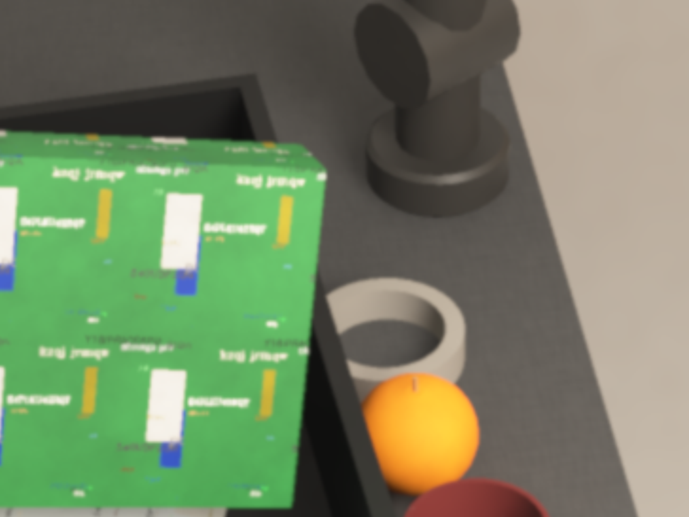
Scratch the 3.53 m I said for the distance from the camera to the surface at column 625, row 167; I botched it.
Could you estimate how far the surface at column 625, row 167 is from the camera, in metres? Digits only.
3.04
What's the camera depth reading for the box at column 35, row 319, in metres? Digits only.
1.42
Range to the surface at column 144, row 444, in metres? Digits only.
1.46
